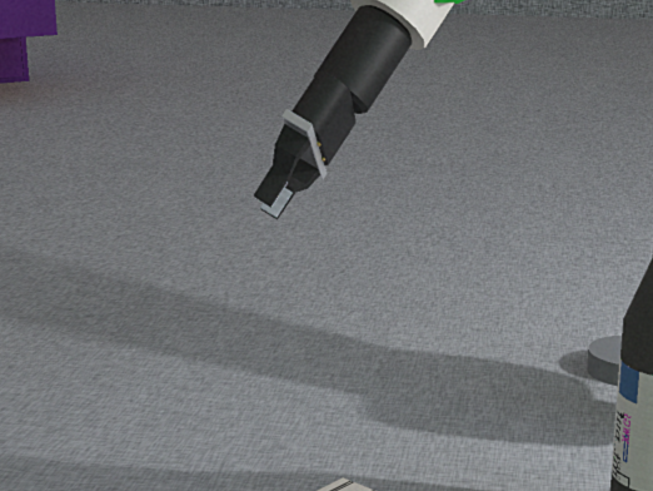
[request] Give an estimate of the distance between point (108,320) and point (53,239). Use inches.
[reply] 11.1 inches.
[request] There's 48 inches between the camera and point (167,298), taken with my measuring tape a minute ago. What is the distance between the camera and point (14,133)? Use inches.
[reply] 78.1 inches.
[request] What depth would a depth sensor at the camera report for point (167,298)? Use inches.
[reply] 48 inches.
